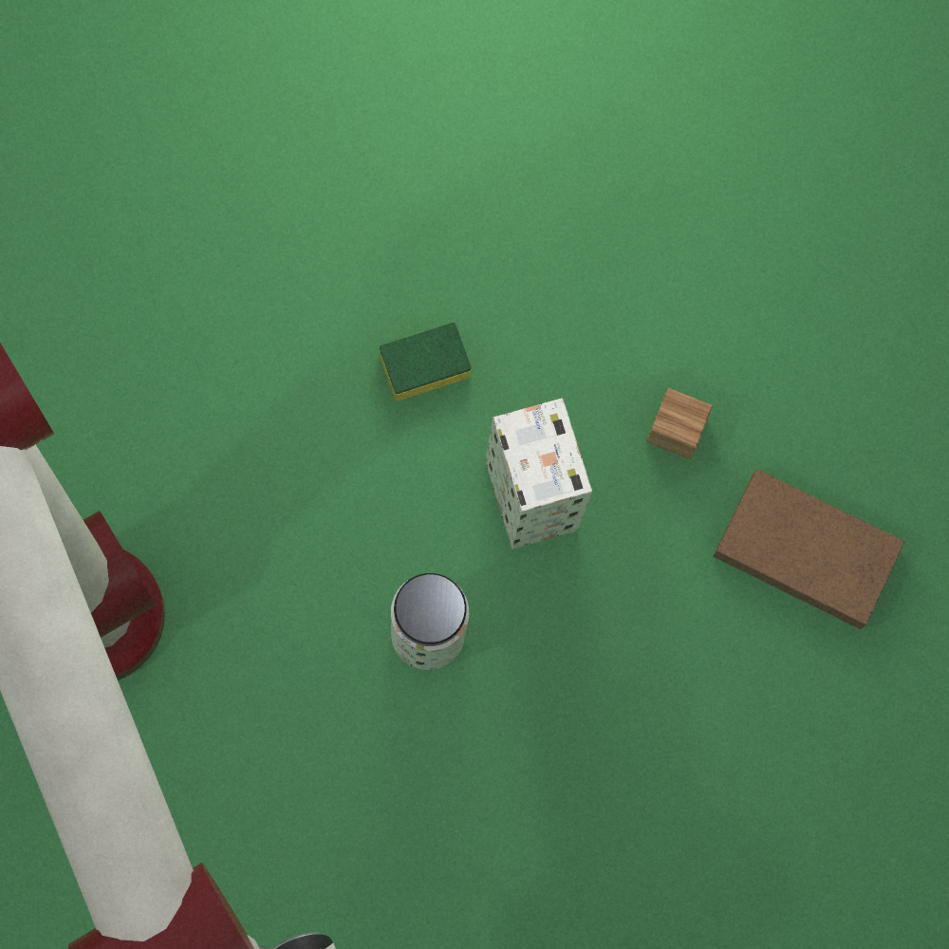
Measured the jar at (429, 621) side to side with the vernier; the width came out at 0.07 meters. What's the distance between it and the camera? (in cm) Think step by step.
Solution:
Real size = 7.0 cm (as stated)
Edges: (391, 621), (467, 621)
Size in pixels = 467 - 391 = 76 px
Focal length ≈ 2150 px
Depth = focal length * real size / size in pixels = 2150 * 7.0 / 76 = 198.0 cm
